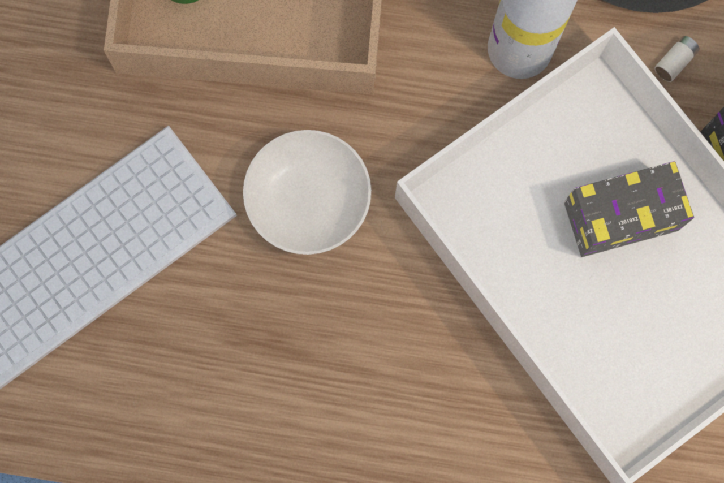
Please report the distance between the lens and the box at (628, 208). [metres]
1.36 meters.
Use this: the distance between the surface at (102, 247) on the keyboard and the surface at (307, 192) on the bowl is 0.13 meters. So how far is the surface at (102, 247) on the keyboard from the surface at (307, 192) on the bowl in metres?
0.13 meters.
